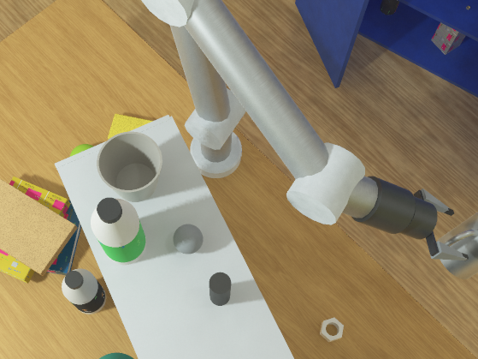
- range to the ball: 93.8 cm
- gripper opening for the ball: 4.1 cm
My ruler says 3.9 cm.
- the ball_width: 3.9 cm
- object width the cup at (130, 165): 9.1 cm
